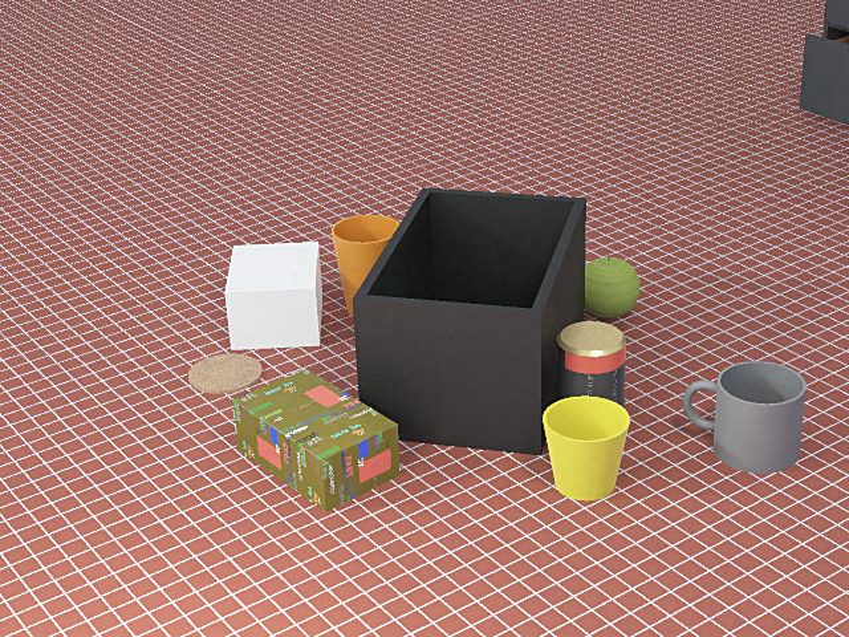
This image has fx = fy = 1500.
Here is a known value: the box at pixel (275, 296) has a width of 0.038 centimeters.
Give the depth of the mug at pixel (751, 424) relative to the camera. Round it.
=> 153 centimeters
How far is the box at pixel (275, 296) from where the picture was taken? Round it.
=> 180 centimeters
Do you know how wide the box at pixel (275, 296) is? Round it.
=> That 0.038 centimeters doesn't fit this picture. I'd estimate 11 centimeters.
